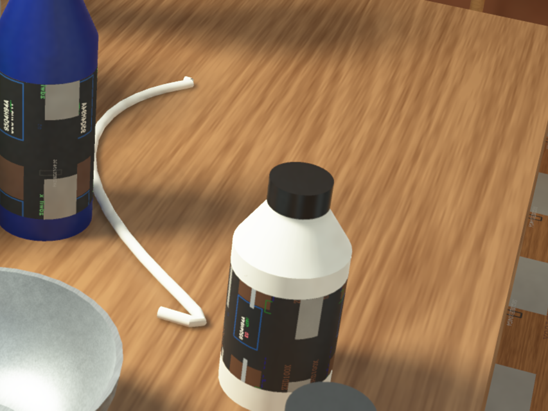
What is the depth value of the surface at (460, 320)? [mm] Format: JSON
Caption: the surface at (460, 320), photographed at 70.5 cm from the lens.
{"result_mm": 705}
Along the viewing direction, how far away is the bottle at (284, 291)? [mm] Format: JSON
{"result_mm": 581}
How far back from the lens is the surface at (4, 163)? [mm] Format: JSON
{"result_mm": 709}
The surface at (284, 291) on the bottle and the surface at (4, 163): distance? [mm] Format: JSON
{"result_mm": 212}
